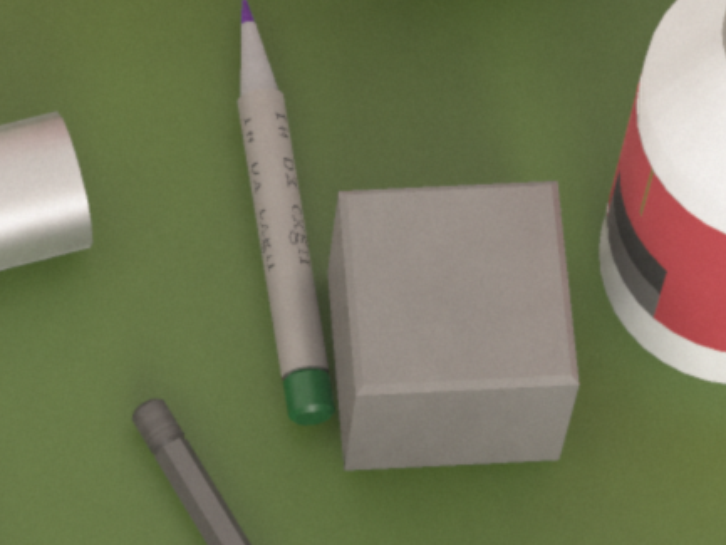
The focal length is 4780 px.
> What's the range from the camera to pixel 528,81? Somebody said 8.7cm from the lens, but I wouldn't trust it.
~94.8cm
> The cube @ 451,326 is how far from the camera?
~88.2cm
